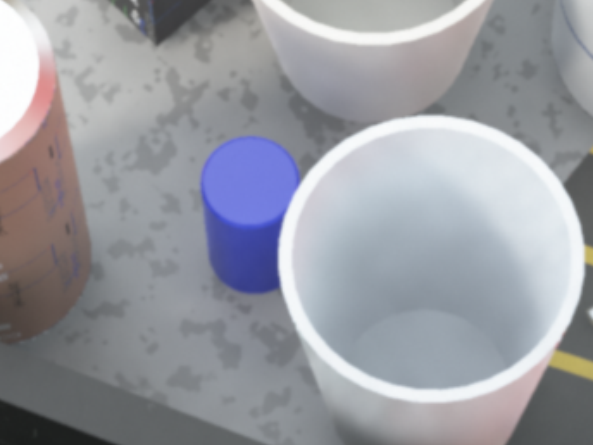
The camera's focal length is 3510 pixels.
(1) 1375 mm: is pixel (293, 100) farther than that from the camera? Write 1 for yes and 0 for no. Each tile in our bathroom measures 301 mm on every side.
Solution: 0
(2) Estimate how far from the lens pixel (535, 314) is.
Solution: Pixel (535, 314) sits about 920 mm away.
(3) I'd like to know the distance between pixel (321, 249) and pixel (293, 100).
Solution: About 105 mm apart.
